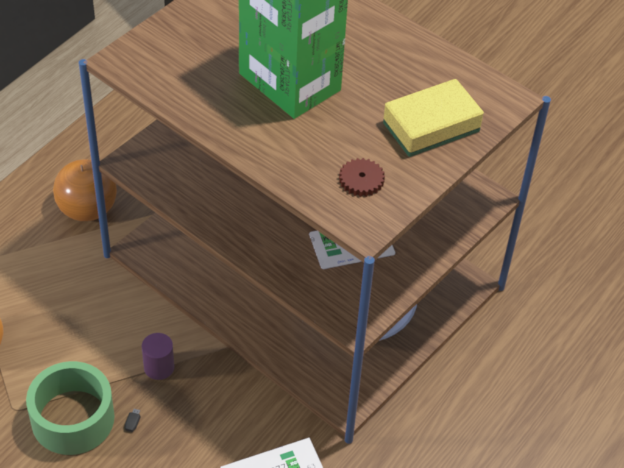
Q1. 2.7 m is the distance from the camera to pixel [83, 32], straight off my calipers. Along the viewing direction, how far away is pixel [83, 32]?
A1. Using the given value, 2.7 m.

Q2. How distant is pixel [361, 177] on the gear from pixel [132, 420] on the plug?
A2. It comes to 0.36 m.

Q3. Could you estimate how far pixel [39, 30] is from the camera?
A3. 2.59 m.

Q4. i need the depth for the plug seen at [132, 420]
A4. The depth is 1.32 m.

